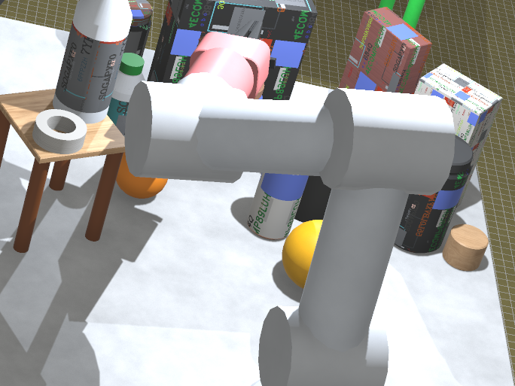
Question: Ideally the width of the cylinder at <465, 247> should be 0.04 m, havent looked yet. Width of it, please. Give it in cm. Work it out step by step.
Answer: Depth ≈ 235.7 cm
Opposite edges: (446, 240), (483, 255)
Apparent size = √((483 - 446)² + (255 - 240)²) = 40 px
Focal length ≈ 1970 px
Physical size = depth × apparent size / focal length = 235.7 × 40 / 1970 = 4.8 cm
